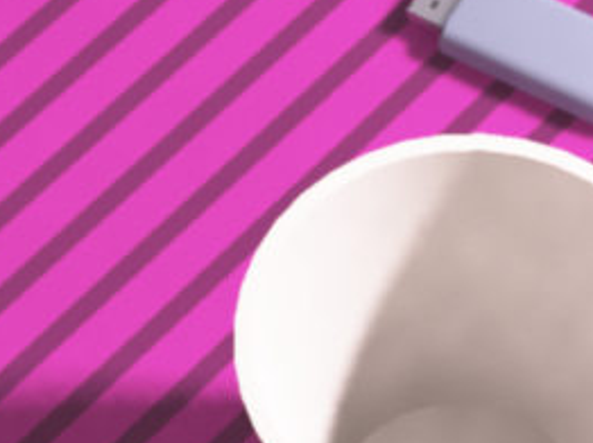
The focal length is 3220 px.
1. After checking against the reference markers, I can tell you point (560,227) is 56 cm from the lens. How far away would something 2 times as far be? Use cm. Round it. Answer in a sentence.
Going by the figure you gave, it's 112 cm.
